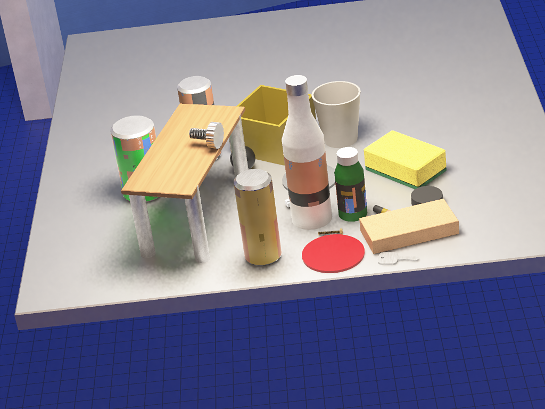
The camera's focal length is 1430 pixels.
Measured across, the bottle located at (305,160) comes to 0.2 feet.
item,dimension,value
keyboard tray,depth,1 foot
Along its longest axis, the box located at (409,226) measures 0.4 feet.
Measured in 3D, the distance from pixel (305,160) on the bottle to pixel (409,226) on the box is 0.6 feet.
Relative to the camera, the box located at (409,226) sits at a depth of 6.6 feet.
